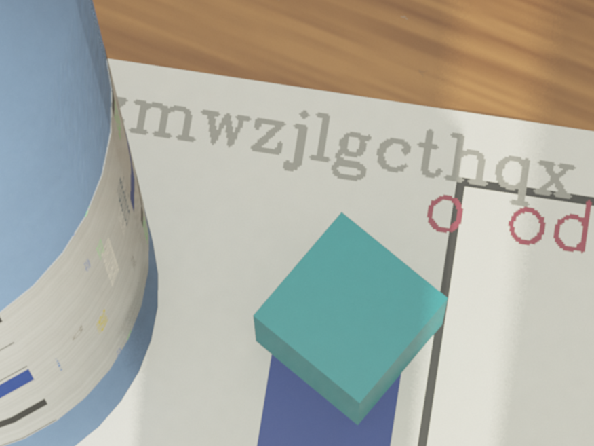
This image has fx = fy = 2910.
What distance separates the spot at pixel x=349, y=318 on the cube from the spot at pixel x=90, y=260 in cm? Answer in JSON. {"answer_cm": 11}
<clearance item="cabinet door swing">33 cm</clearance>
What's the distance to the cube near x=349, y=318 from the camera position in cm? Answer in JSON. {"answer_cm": 62.8}
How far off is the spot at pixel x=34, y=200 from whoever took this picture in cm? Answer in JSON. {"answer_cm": 46.2}
